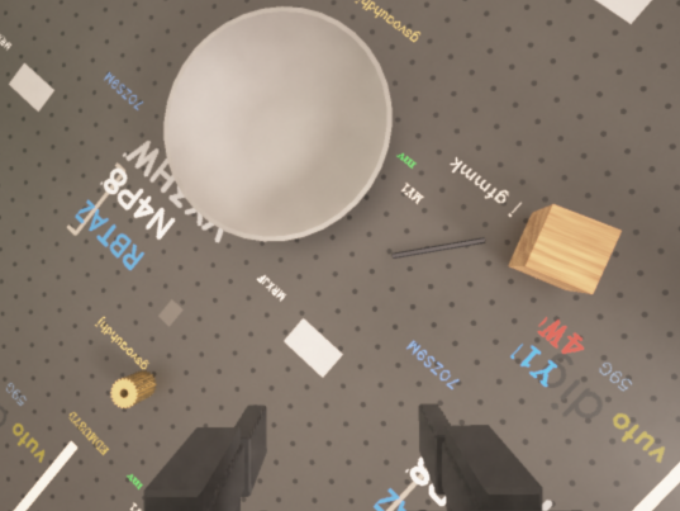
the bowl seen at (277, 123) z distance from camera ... 28 cm
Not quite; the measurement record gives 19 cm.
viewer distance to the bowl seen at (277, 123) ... 19 cm
